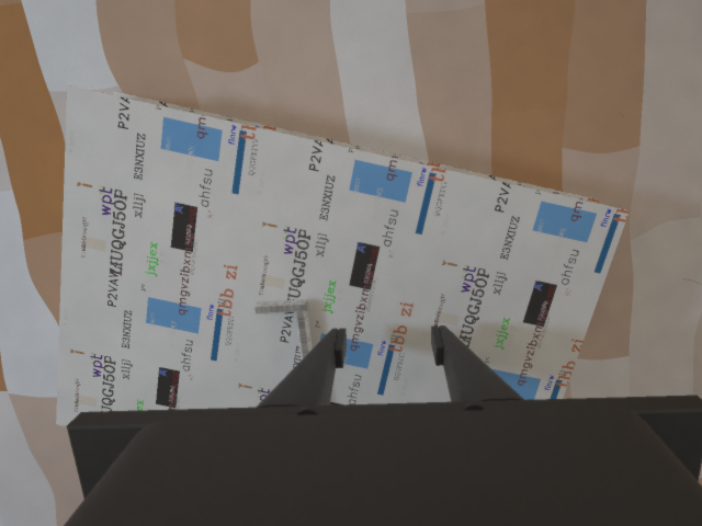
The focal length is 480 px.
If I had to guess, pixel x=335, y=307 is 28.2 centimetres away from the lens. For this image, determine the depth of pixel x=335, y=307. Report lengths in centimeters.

16.9 centimetres, roughly.

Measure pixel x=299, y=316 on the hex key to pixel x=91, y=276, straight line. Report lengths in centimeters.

approx 7.4 centimetres

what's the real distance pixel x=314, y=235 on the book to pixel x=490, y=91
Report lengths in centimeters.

~8.1 centimetres

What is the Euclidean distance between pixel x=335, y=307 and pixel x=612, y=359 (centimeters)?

Close to 11.8 centimetres.

